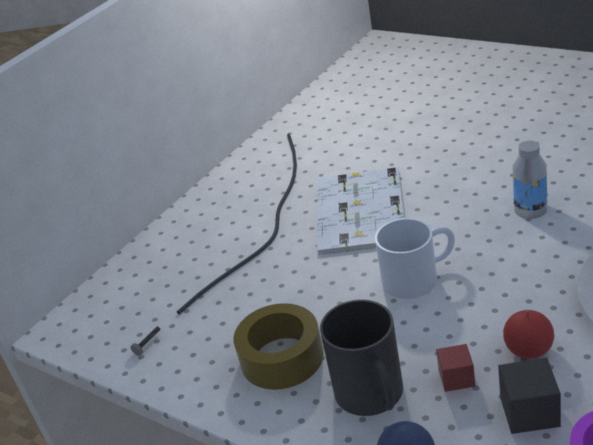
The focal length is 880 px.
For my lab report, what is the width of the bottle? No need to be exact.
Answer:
5 cm
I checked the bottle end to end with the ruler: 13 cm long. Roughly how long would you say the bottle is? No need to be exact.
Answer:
13 cm
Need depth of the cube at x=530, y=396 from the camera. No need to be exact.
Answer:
106 cm
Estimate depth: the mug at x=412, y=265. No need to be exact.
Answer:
129 cm
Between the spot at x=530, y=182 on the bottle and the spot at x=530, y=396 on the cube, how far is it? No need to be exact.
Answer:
44 cm
